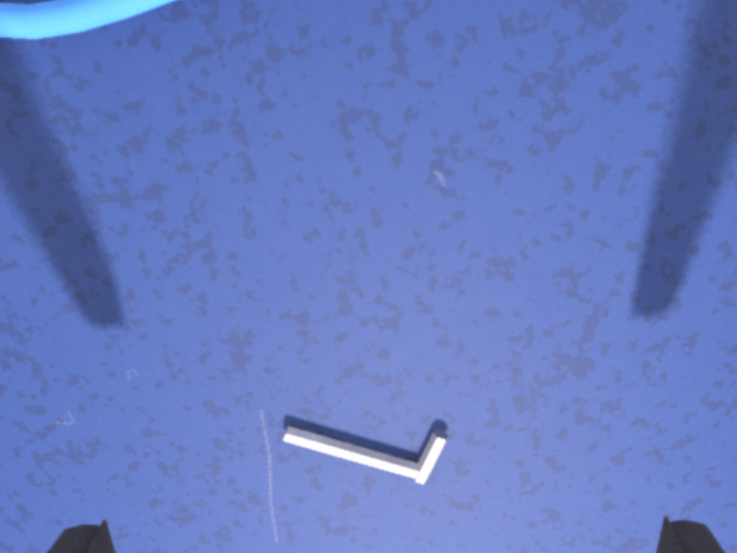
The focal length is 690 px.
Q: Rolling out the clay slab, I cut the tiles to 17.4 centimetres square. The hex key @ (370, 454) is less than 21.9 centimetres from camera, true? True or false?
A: True.
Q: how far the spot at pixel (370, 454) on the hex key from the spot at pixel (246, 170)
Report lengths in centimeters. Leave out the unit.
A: 6.8
